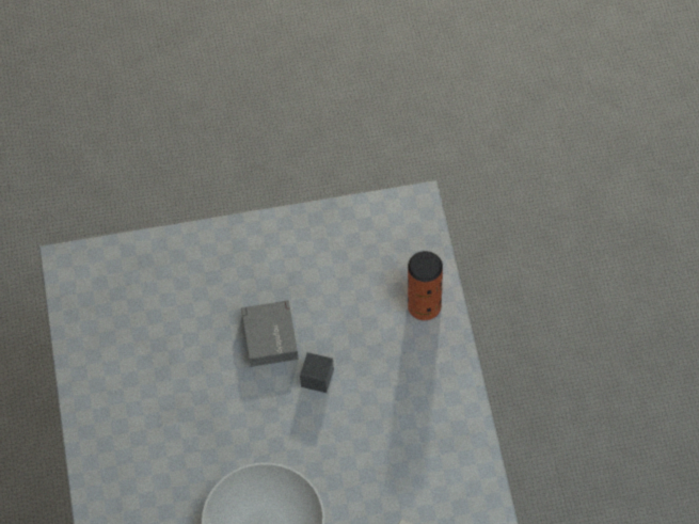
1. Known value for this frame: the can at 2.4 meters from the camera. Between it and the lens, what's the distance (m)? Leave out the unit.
2.4
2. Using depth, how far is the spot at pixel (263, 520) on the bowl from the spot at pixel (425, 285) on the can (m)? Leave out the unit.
0.3
